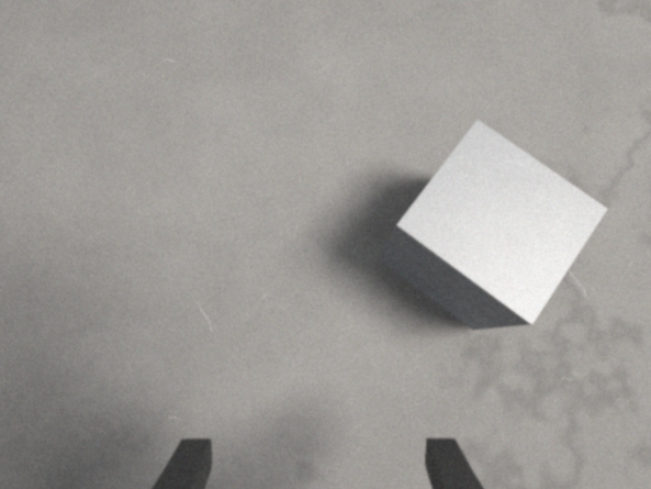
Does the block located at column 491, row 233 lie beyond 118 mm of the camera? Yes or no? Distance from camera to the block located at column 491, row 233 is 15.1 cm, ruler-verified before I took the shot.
yes
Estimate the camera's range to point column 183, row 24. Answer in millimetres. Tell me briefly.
The depth is 233 mm.
